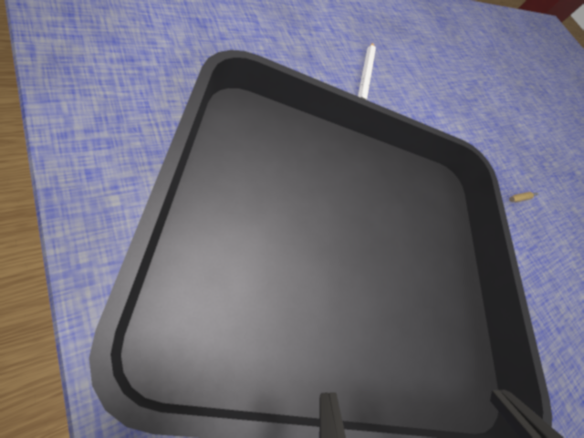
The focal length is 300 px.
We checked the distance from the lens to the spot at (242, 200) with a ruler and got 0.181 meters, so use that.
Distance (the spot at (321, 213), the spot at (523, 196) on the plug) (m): 0.214
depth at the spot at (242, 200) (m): 0.181
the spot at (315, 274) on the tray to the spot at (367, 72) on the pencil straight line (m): 0.199
